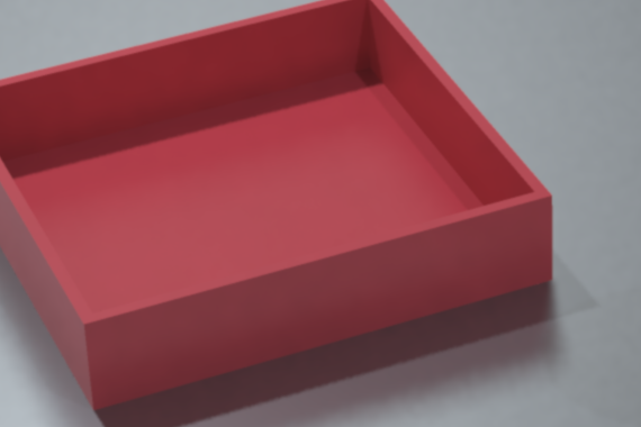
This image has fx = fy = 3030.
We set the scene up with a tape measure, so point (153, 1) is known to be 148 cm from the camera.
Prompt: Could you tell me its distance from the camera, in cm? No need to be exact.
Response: 148 cm.

